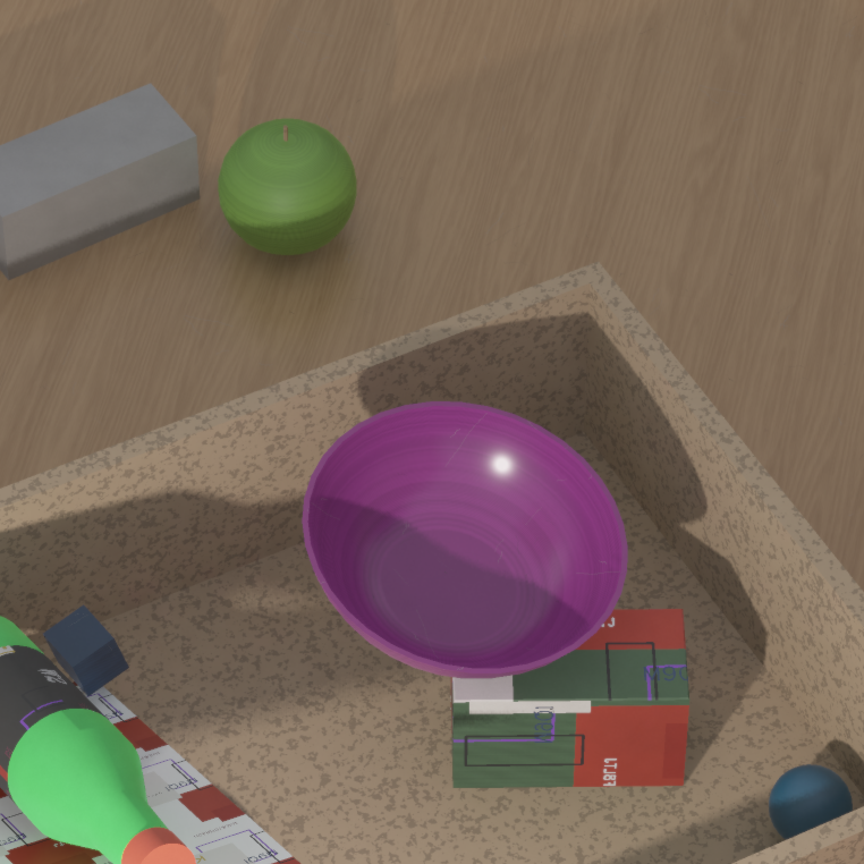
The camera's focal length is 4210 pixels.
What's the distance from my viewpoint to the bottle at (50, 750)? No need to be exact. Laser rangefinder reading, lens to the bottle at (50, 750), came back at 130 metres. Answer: About 2 metres, going by the photo. Is 130 metres a typo?
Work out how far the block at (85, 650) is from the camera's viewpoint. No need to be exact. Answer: 2.1 metres
